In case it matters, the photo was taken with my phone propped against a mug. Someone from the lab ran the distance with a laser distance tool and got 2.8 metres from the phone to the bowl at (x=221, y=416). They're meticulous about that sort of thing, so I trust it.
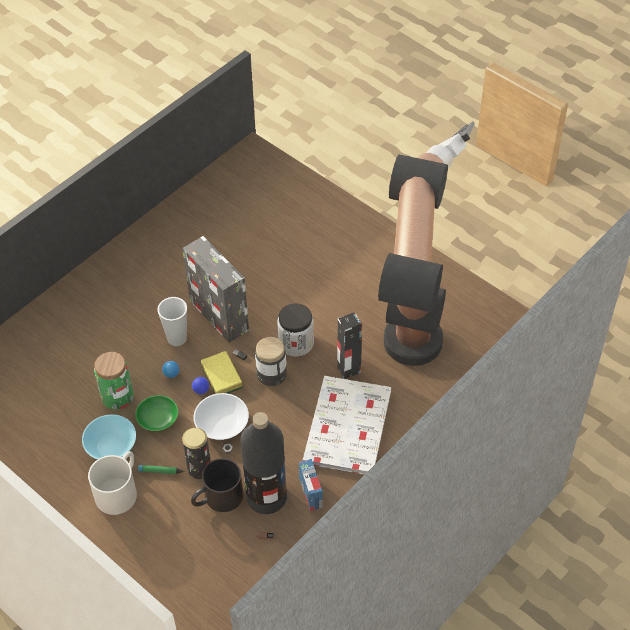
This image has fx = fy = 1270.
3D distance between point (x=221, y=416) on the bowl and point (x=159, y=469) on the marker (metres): 0.19
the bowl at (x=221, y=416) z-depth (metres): 2.8
